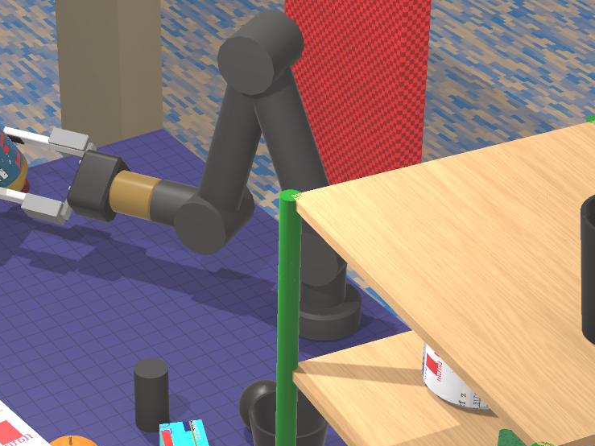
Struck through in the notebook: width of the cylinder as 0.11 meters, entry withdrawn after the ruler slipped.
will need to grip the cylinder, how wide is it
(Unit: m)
0.03 meters
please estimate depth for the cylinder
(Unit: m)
1.92 meters
